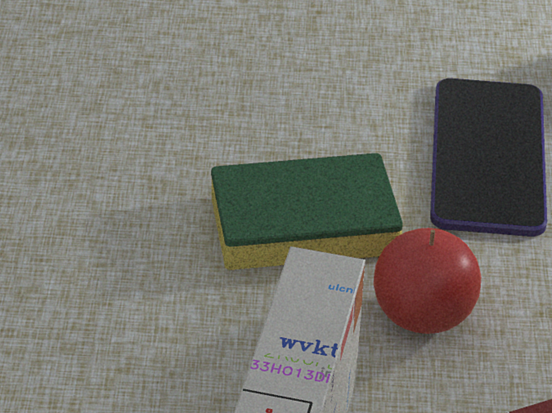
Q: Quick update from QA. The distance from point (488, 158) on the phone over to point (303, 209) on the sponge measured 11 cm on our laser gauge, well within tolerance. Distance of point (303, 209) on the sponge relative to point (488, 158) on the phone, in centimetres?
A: 11 cm
